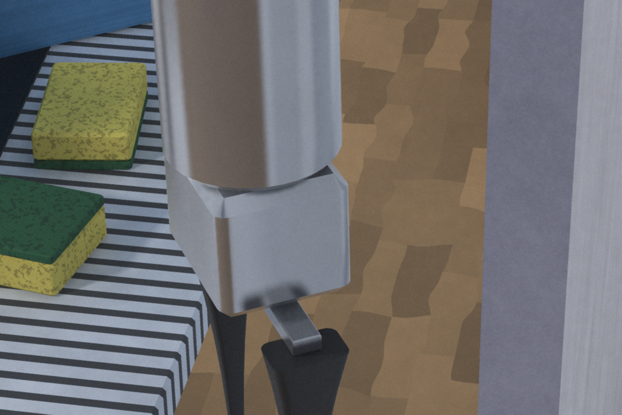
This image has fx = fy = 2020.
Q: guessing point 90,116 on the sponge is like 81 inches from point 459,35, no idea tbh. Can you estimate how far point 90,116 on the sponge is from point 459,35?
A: 74.8 inches
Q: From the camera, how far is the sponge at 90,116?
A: 48.6 inches
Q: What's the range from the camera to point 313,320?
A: 97.1 inches
